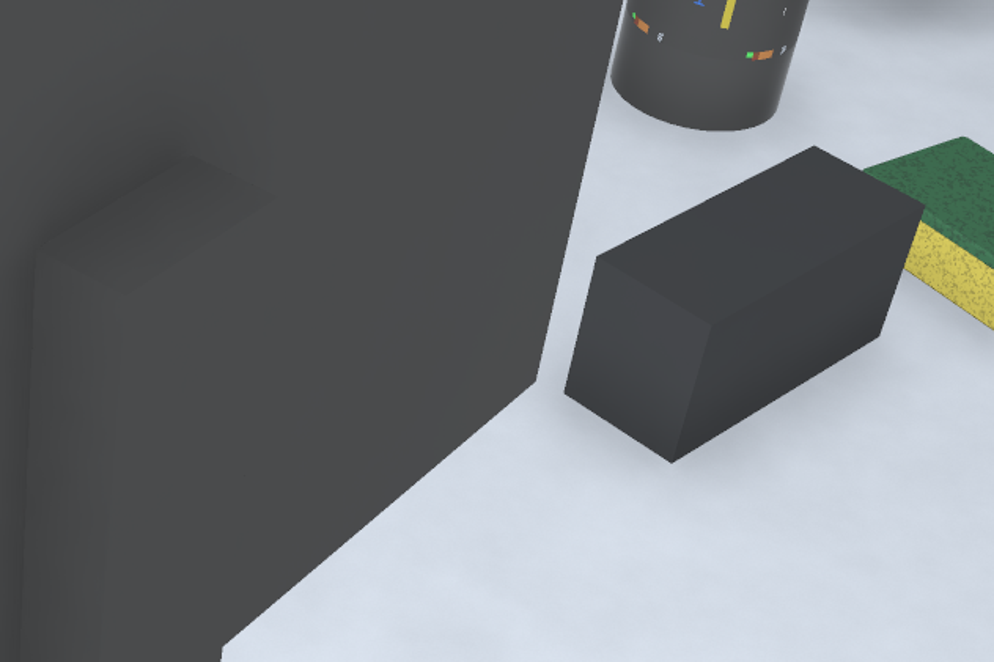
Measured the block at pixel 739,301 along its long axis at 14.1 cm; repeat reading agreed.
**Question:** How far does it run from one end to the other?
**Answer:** 14.1 cm

